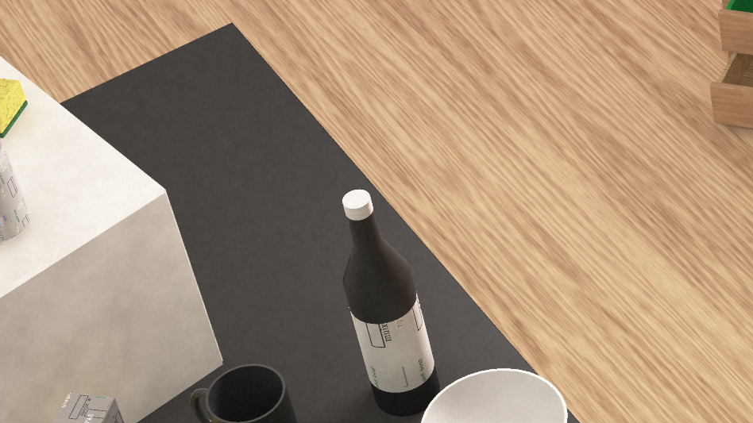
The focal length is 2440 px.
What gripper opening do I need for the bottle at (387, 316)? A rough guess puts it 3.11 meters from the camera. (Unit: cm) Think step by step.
Depth ≈ 266.5 cm
Endpoints: (350, 310), (416, 294)
Span in pixels = sqrt((416 - 350)^2 + (310 - 294)^2) = 68 px
Actual span = depth * span in pixels / focal length = 266.5 * 68 / 2440 = 7.4 cm
